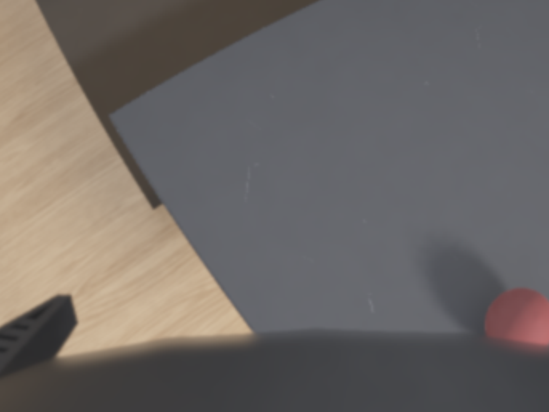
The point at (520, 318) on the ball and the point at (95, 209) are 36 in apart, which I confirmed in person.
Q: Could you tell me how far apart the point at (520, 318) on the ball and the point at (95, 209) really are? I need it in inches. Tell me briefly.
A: 36 in, as you mentioned.
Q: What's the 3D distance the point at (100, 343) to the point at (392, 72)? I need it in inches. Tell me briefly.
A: 31 in
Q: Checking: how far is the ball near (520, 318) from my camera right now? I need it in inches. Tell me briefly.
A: 12 in.
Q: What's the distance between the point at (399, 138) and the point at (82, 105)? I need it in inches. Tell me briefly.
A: 36 in
